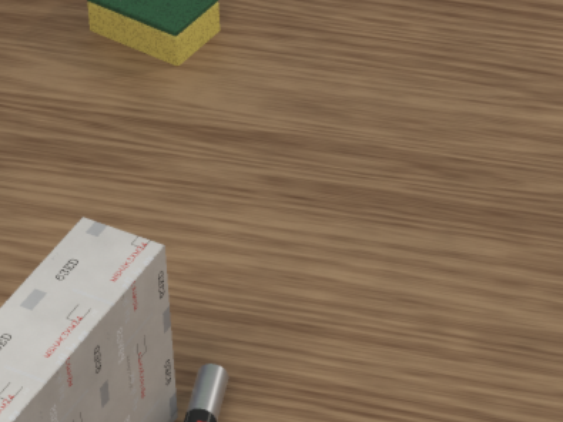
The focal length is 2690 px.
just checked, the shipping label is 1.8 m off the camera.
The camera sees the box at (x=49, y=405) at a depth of 1.6 m.
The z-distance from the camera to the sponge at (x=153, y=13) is 2.1 m.
